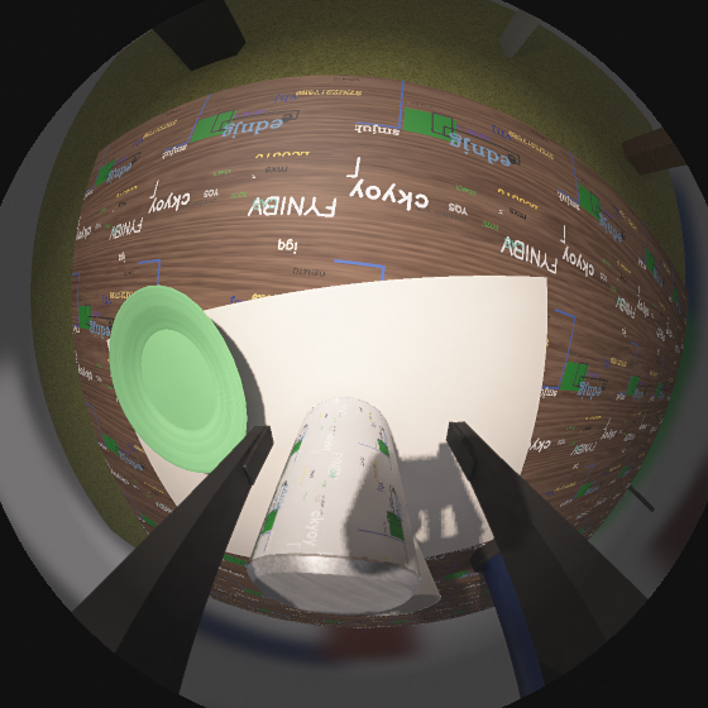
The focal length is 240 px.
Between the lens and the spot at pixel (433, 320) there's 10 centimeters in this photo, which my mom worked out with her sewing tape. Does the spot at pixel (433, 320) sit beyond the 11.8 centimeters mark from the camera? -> nope
